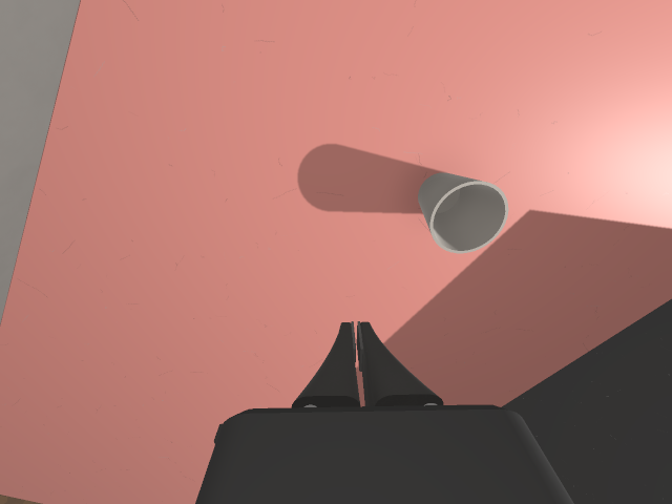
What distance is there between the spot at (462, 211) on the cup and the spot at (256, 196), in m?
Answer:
0.24 m
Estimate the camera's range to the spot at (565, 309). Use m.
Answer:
0.44 m
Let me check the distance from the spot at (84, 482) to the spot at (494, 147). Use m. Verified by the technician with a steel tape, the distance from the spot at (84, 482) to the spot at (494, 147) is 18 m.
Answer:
Roughly 1.04 m. The 18 m figure must have the wrong number or unit.
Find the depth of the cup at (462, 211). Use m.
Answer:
0.33 m
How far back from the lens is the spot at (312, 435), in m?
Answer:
0.07 m
